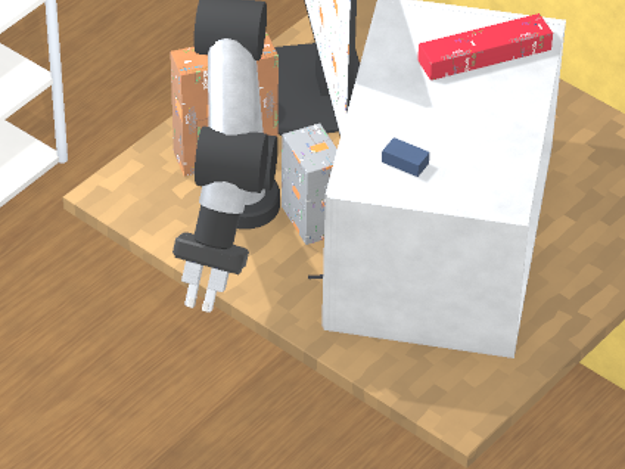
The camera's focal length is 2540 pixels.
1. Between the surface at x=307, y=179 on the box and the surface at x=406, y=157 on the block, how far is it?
0.24m
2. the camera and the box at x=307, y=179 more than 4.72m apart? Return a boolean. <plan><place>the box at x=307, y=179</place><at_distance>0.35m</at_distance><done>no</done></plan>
False
